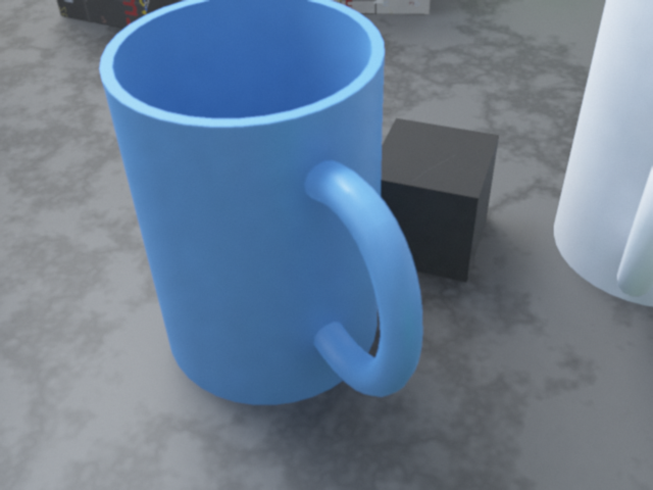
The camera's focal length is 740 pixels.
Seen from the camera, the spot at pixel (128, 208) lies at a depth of 29.9 cm.
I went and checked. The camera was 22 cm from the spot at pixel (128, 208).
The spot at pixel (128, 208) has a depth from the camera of 22 cm.
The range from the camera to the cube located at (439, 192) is 17.7 cm.
